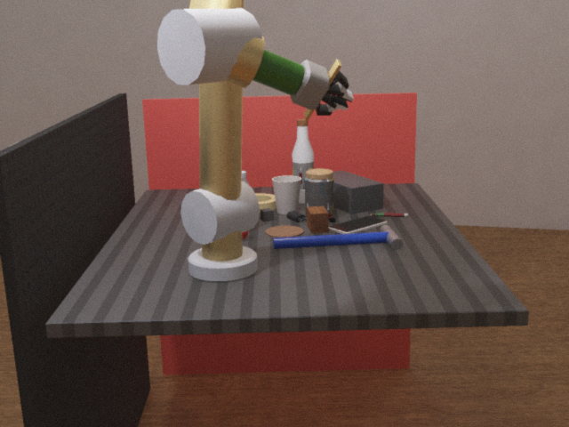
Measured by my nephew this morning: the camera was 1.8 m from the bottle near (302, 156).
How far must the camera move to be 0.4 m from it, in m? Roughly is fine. 1.4 m
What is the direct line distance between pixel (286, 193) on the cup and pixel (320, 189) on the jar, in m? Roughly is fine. ~0.1 m
